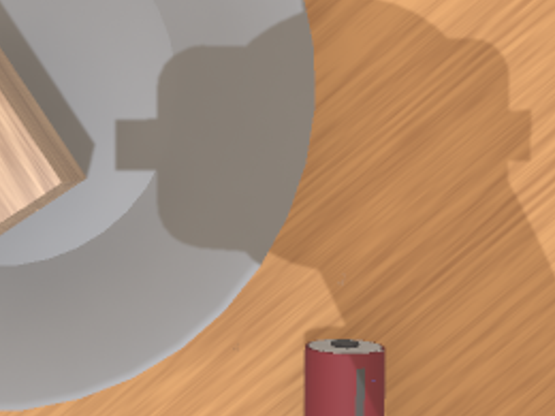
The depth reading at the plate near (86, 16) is 0.326 metres.
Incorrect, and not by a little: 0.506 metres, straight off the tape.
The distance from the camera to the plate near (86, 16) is 0.506 metres.
